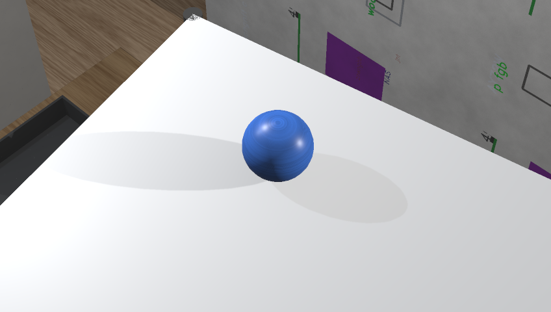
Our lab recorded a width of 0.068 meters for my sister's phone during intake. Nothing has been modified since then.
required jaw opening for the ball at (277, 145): 0.039 meters
